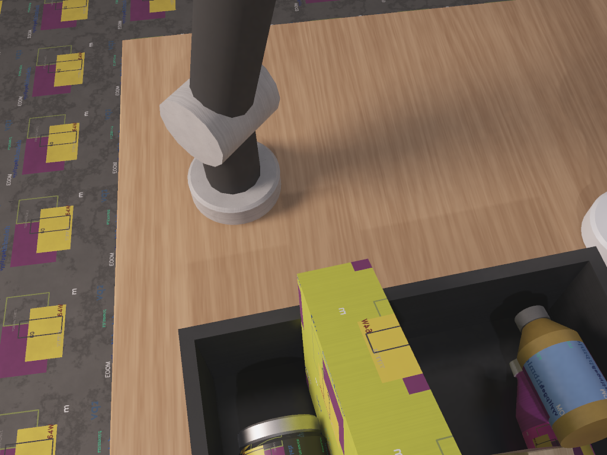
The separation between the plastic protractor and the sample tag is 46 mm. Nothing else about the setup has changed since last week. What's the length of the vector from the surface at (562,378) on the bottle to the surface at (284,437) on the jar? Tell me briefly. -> Looks like 239 mm.
